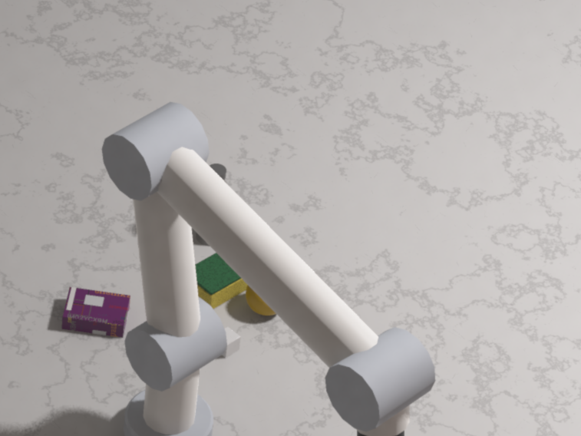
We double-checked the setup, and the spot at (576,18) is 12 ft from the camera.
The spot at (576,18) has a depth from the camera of 12 ft.
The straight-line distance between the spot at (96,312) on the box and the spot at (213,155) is 1.1 ft.
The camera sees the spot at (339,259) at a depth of 10.8 ft.
